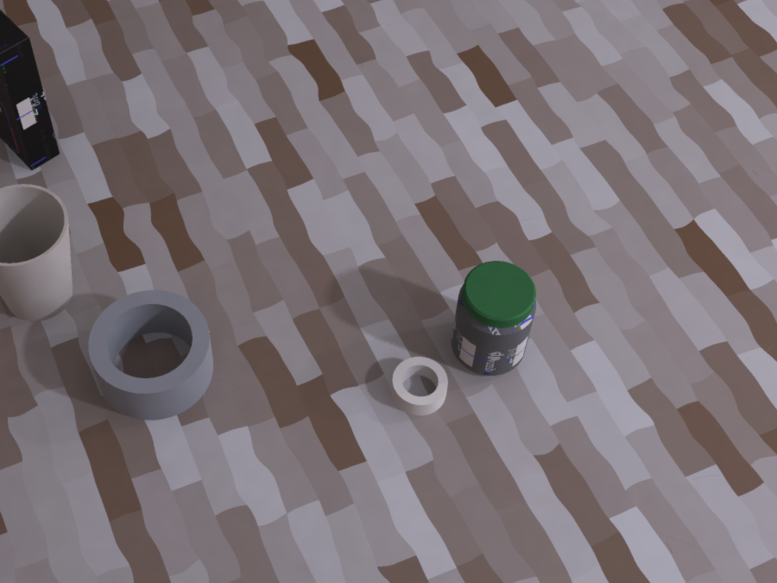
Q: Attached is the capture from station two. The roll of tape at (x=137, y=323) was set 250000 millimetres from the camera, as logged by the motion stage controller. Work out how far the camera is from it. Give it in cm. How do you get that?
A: 250000 millimetres can't be right, so I'll go by the picture.
True span: about 10.3 cm
Endpoints: (94, 369), (210, 340)
Span in the image = sqrt((210 - 94)^2 + (369 - 340)^2) = 120 px
Focal length: about 1220 px
Depth = focal length * true span / span in the image = 1220 * 10.3 / 120 = 104.7 cm
